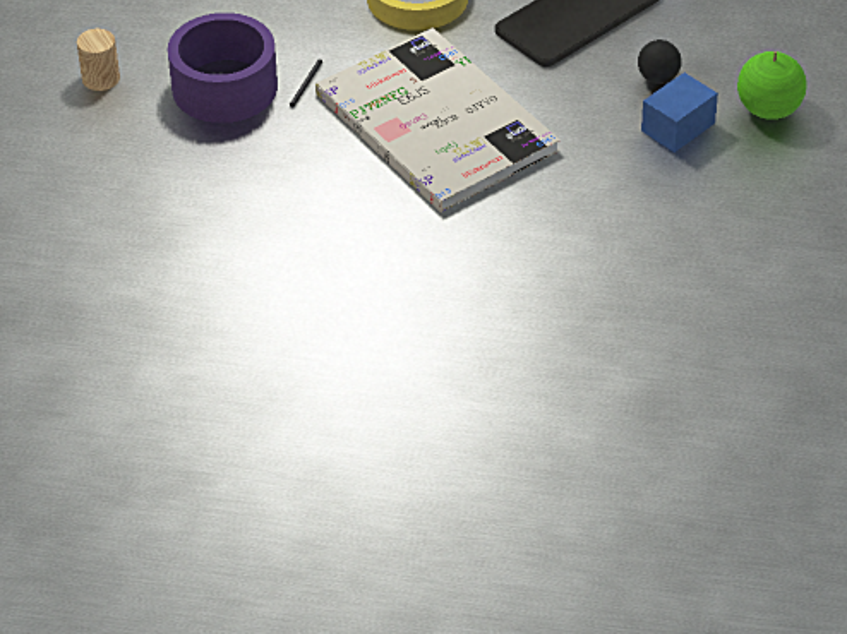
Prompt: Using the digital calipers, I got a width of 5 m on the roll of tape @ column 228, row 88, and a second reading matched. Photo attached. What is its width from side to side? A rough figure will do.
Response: That 5 m doesn't fit this picture. I'd estimate 0.1 m.

